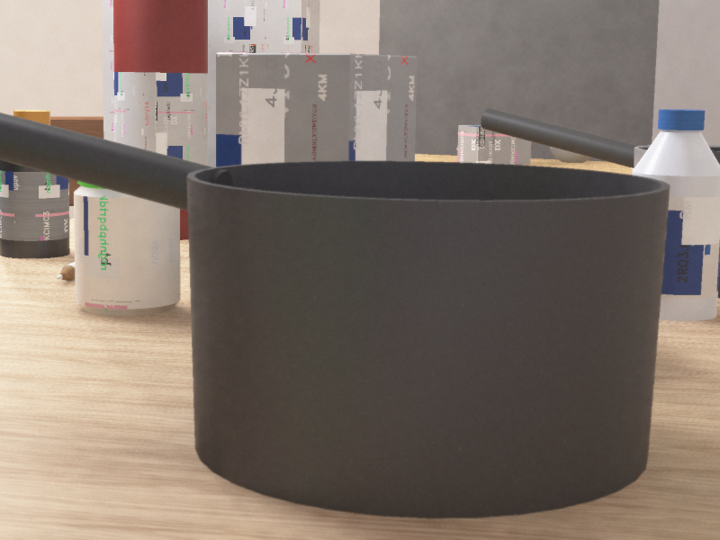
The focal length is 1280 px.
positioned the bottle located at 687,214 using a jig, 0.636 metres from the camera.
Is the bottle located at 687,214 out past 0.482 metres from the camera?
yes
